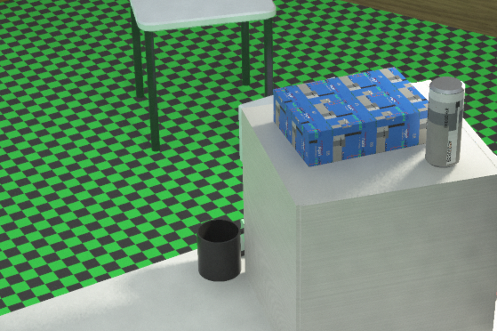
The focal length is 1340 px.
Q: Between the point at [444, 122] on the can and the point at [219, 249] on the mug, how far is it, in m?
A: roughly 0.53 meters
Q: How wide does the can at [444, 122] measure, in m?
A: Around 0.05 meters across.
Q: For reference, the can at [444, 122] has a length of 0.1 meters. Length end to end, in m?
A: You said it's 0.1 meters.
